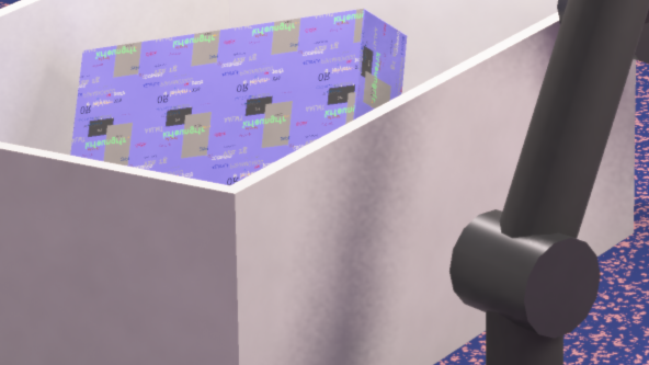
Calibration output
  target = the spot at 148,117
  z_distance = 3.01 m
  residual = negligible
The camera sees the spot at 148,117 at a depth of 3.01 m.
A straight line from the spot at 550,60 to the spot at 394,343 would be 0.28 m long.
